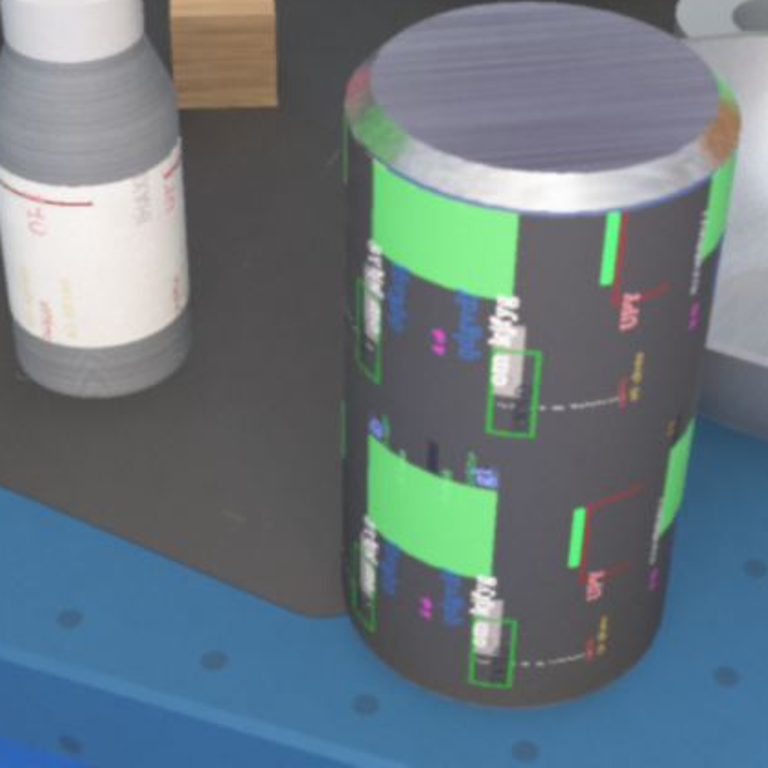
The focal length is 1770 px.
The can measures 6 centimetres across.
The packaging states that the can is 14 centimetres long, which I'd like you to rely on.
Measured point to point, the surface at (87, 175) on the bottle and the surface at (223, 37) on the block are 15 centimetres apart.
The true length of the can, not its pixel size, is 14 centimetres.
